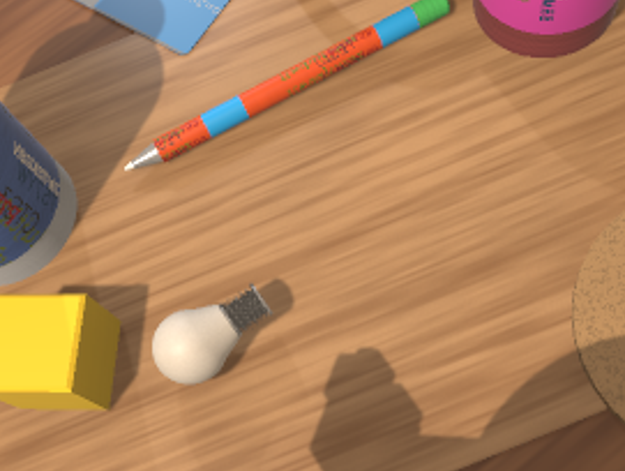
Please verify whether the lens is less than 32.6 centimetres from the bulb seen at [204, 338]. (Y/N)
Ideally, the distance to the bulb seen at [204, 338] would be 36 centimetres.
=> Y
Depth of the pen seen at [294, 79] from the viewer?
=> About 31.9 centimetres
